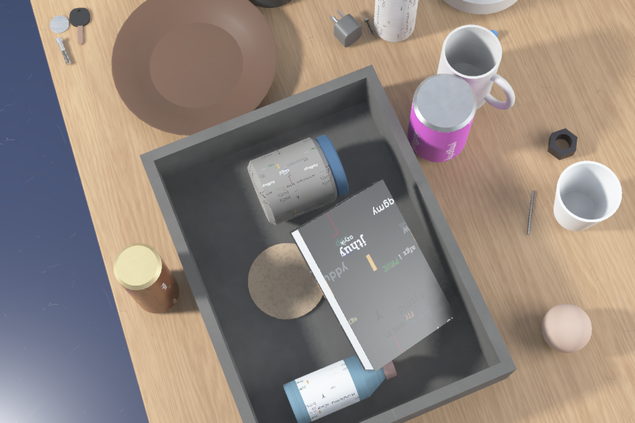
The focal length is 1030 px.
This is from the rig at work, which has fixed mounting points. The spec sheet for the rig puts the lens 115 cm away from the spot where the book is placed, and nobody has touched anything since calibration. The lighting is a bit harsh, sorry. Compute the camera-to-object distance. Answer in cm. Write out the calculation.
Depth = 115.0 cm (your figure)
So the depth is 115.0 cm.
